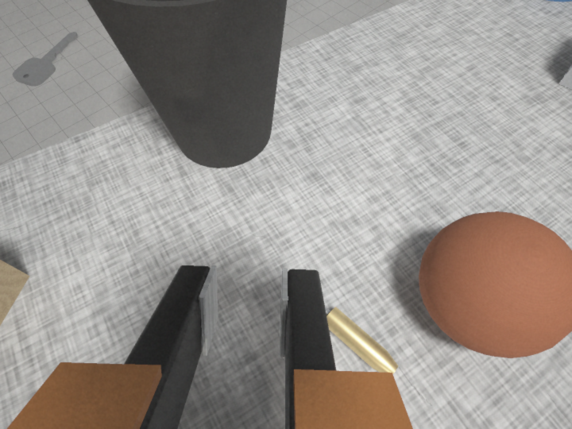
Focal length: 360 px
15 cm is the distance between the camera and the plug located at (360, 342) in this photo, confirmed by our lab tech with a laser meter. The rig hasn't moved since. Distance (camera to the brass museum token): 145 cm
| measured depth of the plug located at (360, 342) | 15 cm |
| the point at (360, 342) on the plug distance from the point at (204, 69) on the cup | 12 cm |
